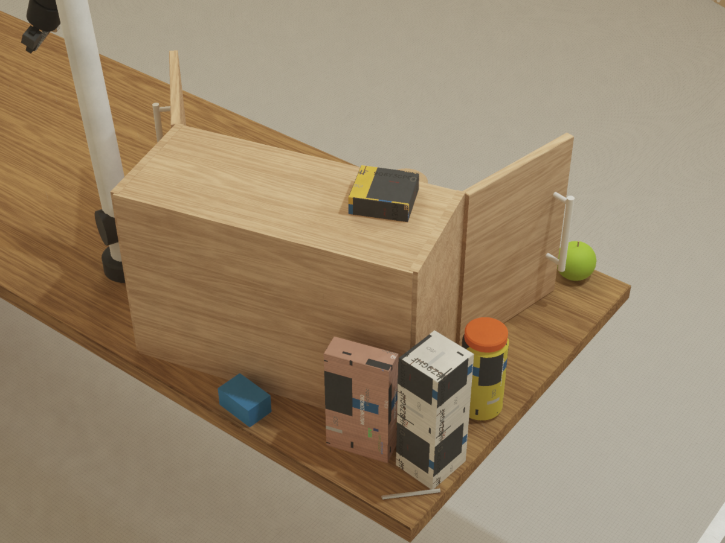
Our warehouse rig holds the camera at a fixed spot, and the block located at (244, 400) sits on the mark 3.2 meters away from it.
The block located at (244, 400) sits 3.2 meters from the camera.
